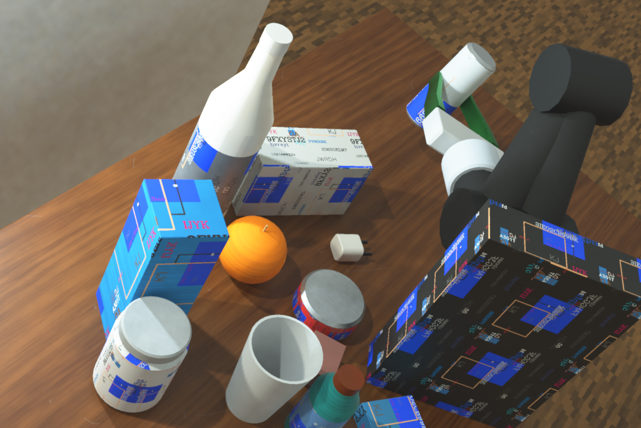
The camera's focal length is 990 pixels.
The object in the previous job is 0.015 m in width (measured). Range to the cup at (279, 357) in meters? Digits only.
1.07

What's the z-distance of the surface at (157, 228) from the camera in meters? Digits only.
0.92

